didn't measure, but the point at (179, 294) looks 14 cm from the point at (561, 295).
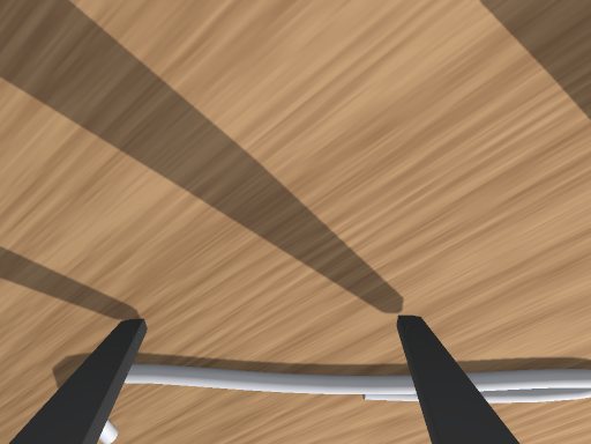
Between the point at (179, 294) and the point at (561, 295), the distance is 11.6 cm.
